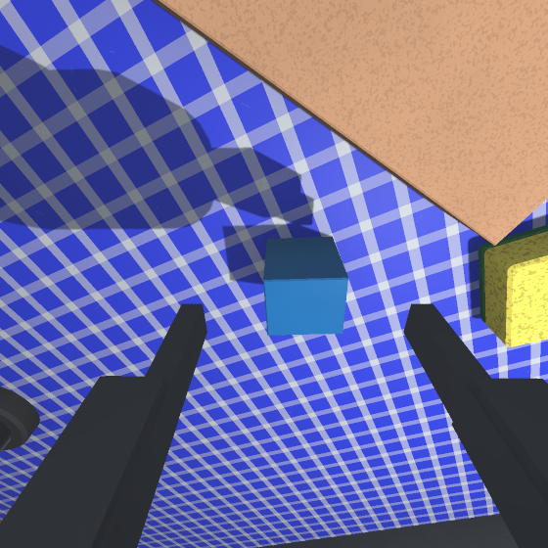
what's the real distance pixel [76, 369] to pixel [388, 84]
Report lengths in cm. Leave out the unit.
32.1
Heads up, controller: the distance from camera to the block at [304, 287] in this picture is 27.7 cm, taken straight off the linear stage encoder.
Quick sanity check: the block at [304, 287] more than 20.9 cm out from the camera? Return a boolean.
True
